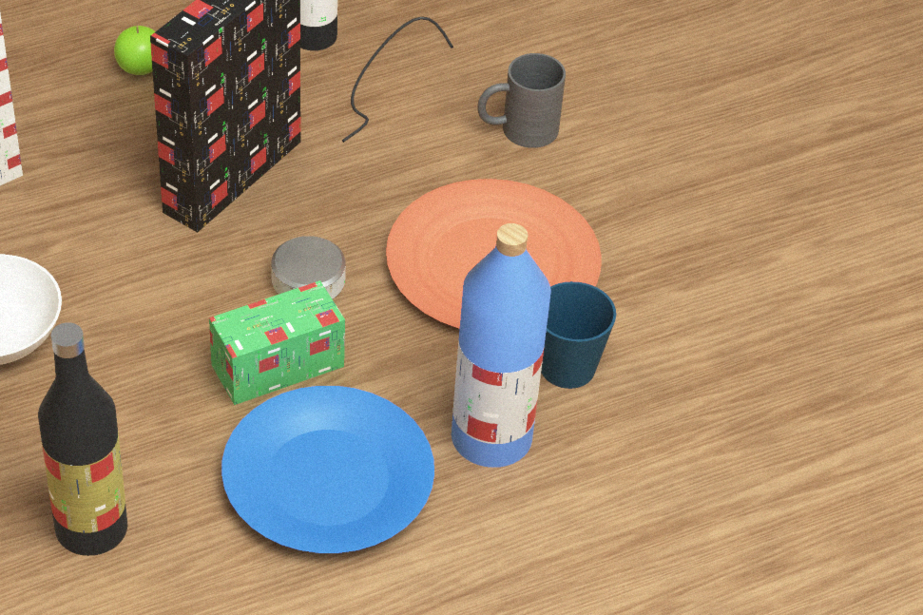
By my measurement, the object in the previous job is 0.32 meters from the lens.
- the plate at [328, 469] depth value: 2.27 meters
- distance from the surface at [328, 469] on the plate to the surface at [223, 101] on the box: 0.45 meters
